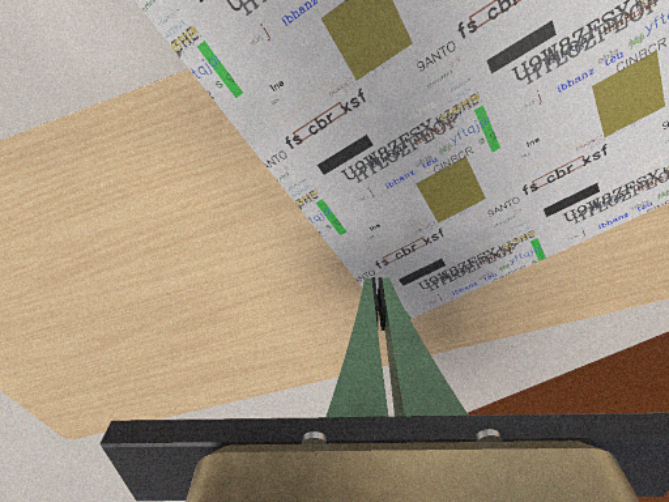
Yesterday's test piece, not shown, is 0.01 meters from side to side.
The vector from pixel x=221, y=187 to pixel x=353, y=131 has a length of 0.079 meters.
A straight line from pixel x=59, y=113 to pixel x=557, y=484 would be 0.246 meters long.
